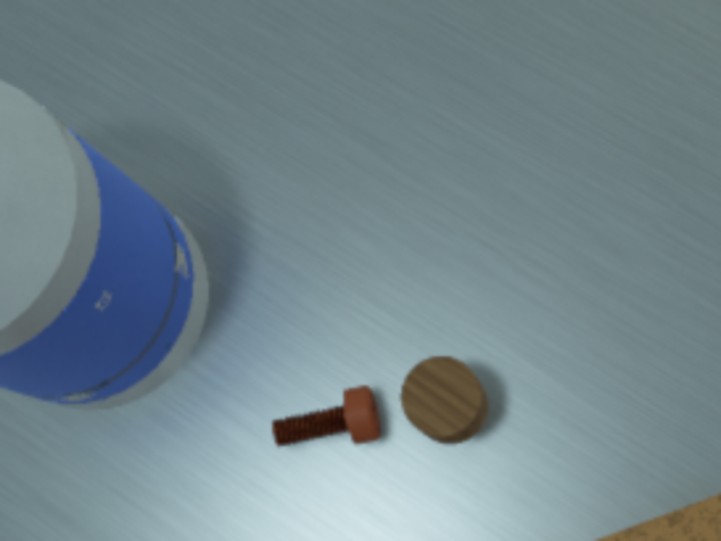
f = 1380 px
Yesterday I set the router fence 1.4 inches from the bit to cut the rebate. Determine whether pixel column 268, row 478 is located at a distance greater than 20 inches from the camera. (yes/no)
No
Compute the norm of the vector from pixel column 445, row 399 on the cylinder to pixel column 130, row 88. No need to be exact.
Pixel column 445, row 399 on the cylinder and pixel column 130, row 88 are 6 inches apart.
